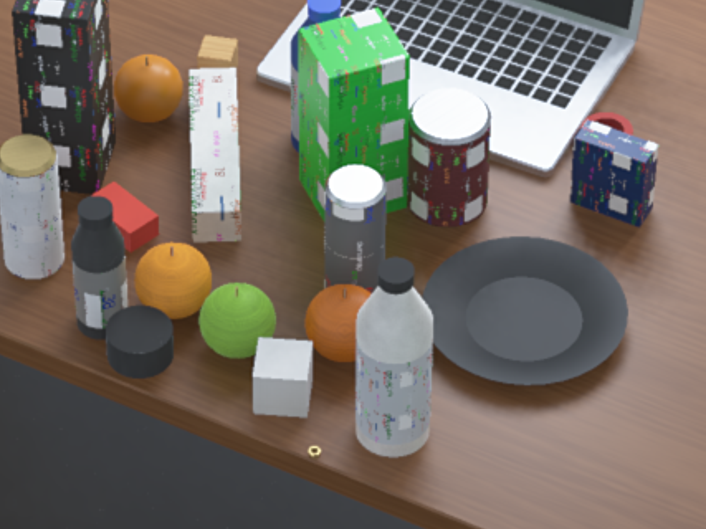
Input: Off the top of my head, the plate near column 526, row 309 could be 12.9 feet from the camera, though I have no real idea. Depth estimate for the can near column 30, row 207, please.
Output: Roughly 9.7 feet.
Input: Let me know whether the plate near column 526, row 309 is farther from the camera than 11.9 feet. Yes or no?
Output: No.
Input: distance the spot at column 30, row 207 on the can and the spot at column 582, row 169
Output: Roughly 1.6 feet.
